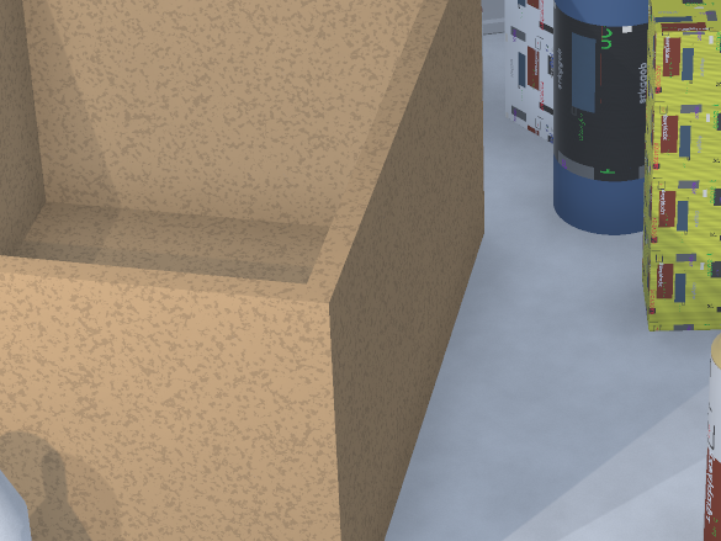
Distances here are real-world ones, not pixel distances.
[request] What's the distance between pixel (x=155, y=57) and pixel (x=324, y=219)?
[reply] Close to 0.15 meters.
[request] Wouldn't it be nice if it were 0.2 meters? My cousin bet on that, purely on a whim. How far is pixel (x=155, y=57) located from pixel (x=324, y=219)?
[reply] Approximately 0.15 meters.
